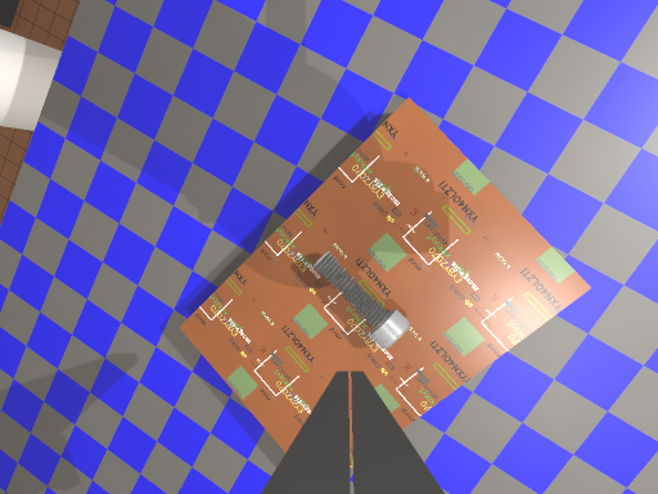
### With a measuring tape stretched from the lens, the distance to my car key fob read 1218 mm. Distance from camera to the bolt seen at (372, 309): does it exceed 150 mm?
Yes.

